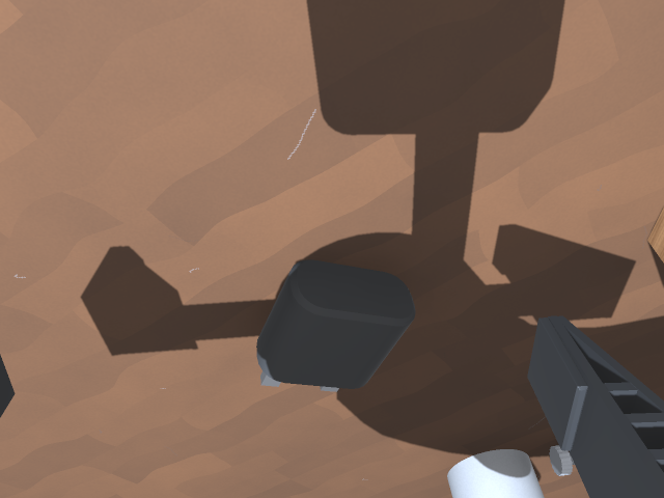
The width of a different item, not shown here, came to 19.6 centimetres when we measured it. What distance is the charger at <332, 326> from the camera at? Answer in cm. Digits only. 17
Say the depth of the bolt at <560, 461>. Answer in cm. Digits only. 29.5
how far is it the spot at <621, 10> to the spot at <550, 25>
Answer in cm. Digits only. 1.7
